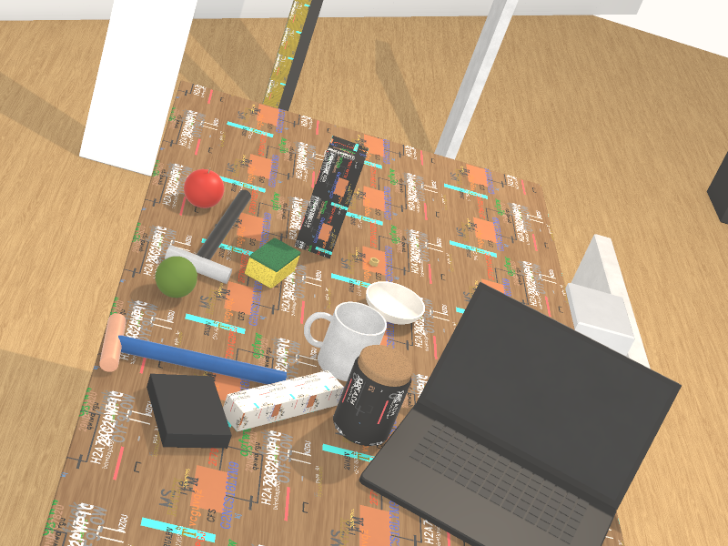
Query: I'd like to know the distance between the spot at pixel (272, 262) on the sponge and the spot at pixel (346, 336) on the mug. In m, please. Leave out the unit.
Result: 0.25
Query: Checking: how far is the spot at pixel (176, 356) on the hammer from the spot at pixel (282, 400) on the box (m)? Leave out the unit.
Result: 0.17
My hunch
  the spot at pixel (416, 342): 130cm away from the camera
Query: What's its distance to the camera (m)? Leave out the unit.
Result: 2.21
